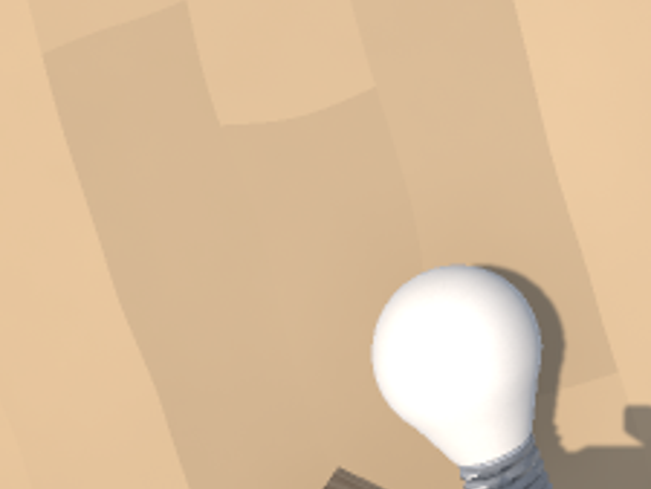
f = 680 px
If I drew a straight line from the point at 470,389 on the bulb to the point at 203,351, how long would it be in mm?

111 mm.

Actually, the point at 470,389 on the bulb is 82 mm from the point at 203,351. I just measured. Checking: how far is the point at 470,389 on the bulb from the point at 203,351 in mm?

82 mm.

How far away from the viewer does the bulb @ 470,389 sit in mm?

133 mm.

